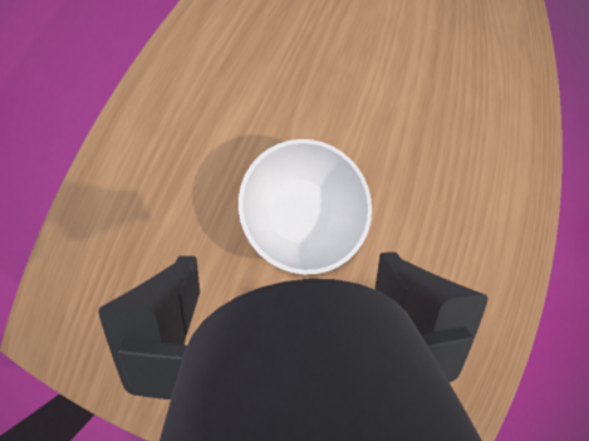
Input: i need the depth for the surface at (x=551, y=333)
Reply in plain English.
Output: It's about 47.1 inches away.
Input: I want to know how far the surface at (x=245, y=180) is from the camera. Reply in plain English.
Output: Maybe 8.8 inches.
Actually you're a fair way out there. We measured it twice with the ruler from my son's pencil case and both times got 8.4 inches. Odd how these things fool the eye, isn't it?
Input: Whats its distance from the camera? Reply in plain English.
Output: That's 8.4 inches.
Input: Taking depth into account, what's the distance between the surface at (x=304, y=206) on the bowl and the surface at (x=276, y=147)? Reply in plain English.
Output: Straight line: 2 inches.
